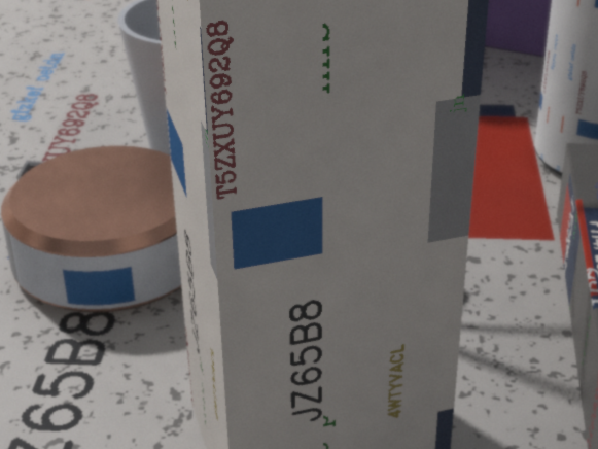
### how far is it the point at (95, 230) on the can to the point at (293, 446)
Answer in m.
0.144

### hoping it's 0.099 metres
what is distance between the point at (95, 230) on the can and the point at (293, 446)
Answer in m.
0.144

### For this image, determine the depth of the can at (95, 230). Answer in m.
0.436

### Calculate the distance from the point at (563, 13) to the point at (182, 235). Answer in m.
0.236

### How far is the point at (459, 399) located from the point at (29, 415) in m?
0.156

